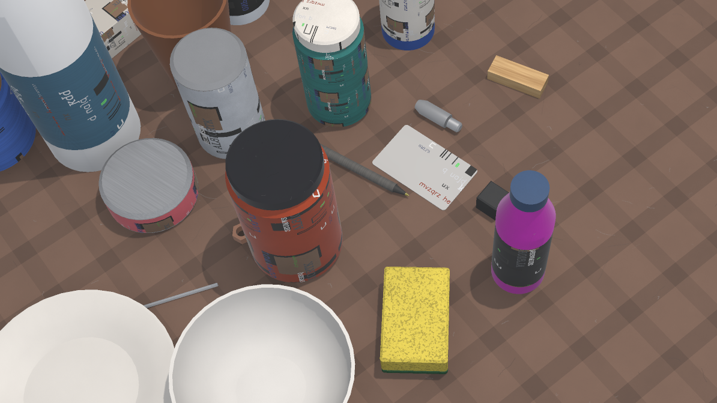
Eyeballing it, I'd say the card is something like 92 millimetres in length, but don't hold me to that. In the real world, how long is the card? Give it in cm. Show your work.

Depth ≈ 100.1 cm
Endpoints: (388, 143), (461, 190)
Apparent span = √((461 − 388)² + (190 − 143)²) = 87 px
Focal length ≈ 1070 px
Real span = depth × apparent span / focal length = 100.1 × 87 / 1070 = 8.1 cm
